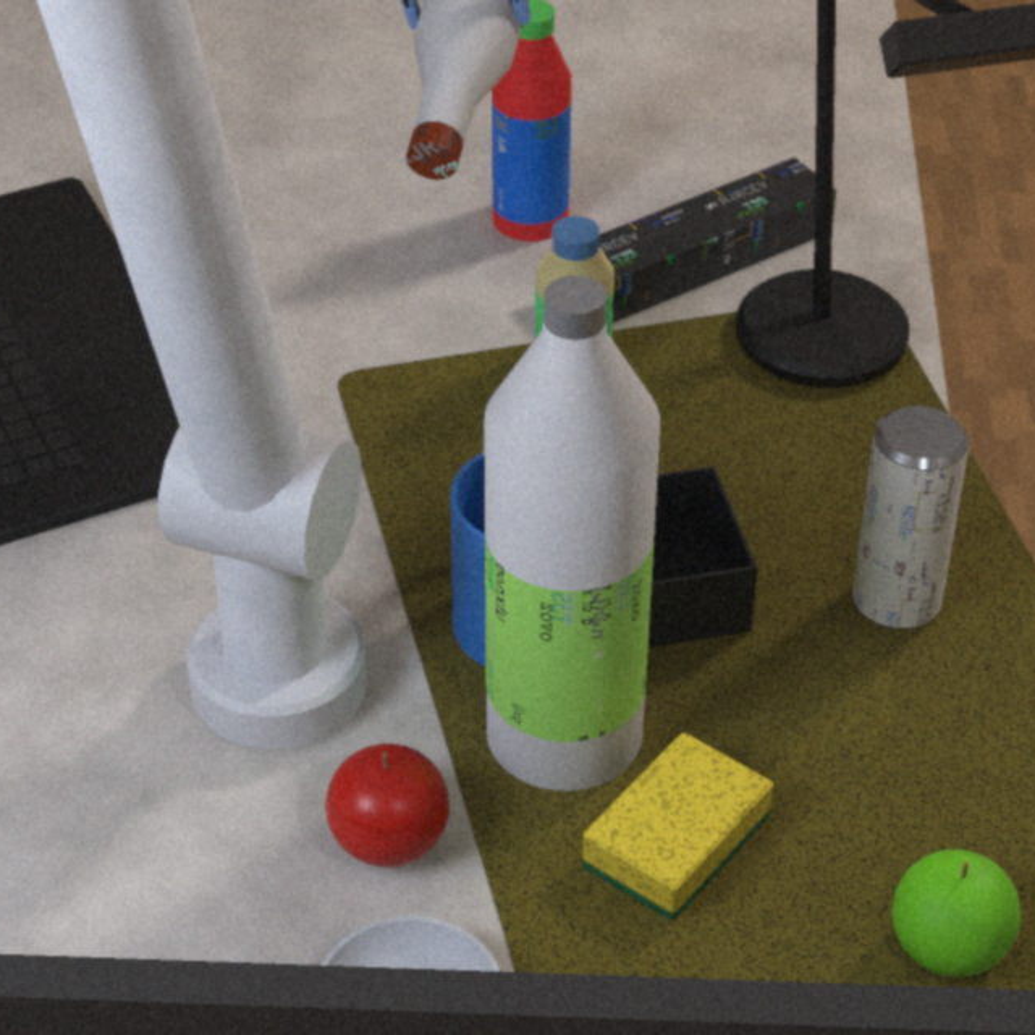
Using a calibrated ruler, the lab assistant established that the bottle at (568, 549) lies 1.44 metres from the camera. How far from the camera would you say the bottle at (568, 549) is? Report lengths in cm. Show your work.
Depth: about 144.0 cm (given)
So the depth is 144.0 cm.
